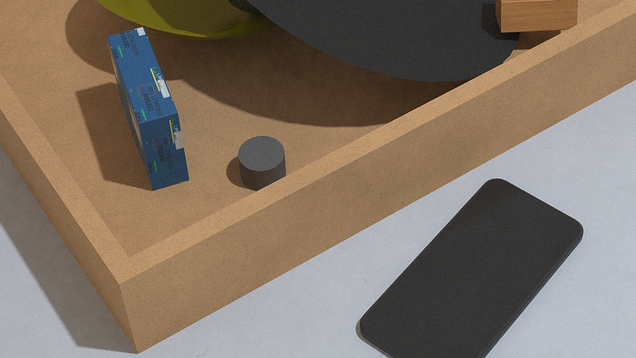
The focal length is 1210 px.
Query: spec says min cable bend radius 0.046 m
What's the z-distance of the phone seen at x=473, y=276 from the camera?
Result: Roughly 0.76 m.
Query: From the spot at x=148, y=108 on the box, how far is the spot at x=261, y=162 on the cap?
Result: The distance is about 0.084 m.
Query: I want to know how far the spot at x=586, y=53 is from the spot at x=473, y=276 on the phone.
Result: About 0.175 m apart.
